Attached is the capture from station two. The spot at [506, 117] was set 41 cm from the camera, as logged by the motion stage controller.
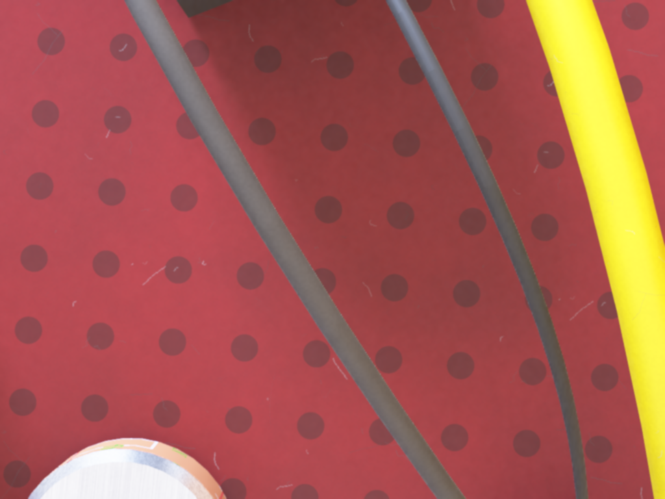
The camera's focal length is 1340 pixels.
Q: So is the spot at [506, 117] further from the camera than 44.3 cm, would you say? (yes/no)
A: No
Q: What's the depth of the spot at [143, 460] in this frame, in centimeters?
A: 38.6 cm
